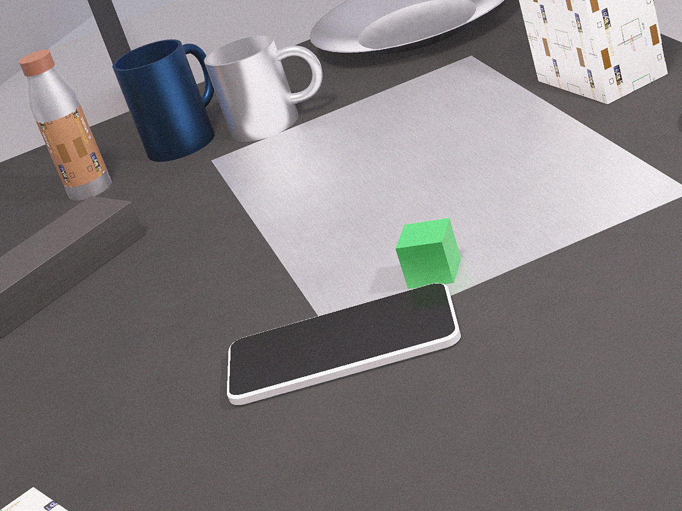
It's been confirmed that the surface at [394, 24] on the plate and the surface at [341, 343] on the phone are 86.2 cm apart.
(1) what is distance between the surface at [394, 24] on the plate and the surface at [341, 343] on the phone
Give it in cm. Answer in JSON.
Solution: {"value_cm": 86.2}
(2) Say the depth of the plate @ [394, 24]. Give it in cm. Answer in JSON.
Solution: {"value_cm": 194.3}
